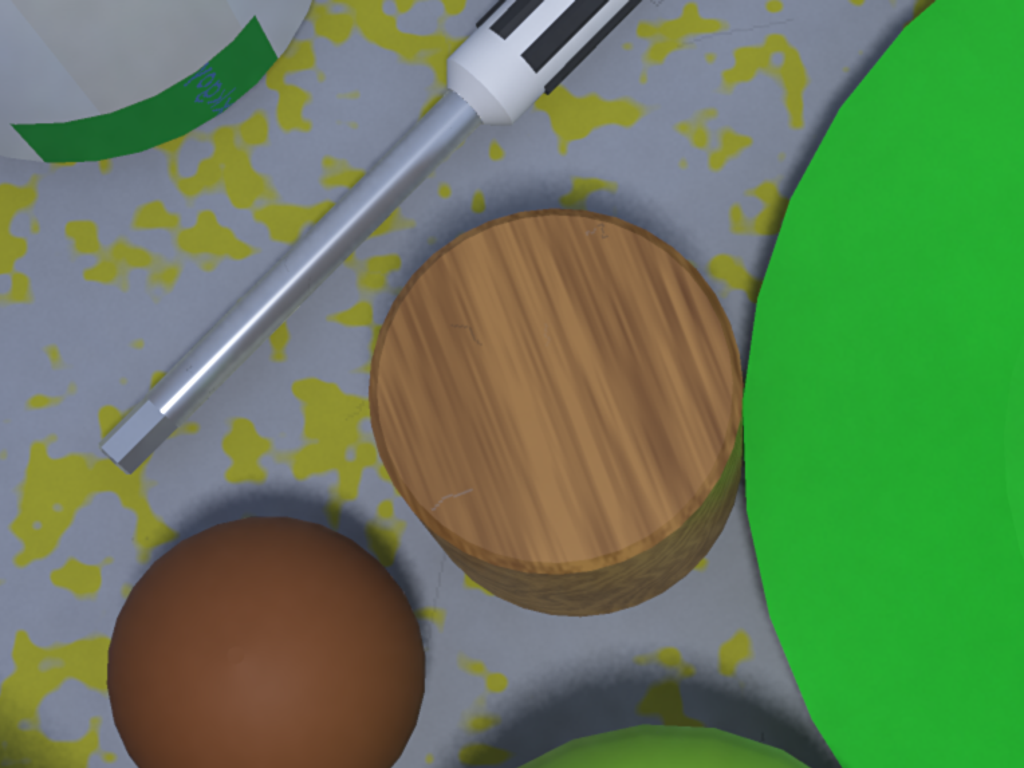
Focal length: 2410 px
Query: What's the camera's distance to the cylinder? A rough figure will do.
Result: 0.31 metres.
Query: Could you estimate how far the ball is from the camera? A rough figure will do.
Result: 0.31 metres.
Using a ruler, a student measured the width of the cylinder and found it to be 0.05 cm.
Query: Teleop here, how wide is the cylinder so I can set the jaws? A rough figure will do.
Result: About 0.05 metres, going by the photo. Is 0.05 cm a typo?
